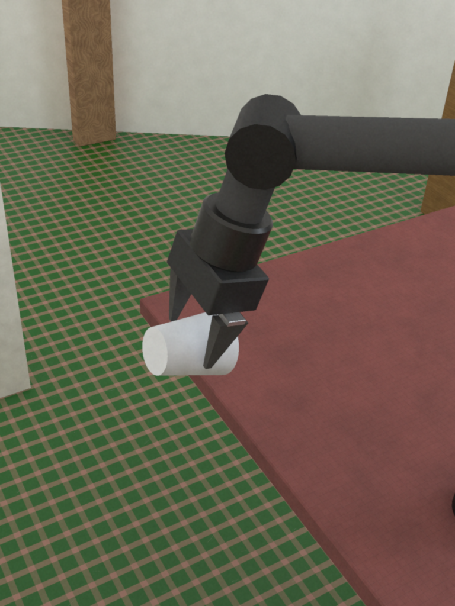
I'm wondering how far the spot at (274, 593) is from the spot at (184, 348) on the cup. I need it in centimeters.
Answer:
Around 123.1cm, point to point.
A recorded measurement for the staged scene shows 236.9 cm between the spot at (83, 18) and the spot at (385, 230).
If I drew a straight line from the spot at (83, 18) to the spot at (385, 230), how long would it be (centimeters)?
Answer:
Based on your figure, 236.9cm.
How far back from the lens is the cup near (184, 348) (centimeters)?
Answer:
It's 75.9cm away.
